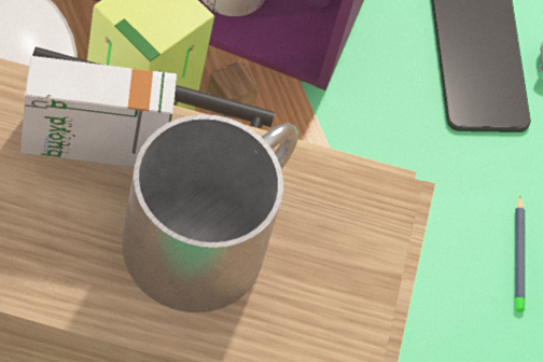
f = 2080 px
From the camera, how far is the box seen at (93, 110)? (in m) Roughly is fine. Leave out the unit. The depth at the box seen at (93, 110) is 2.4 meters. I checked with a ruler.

2.4

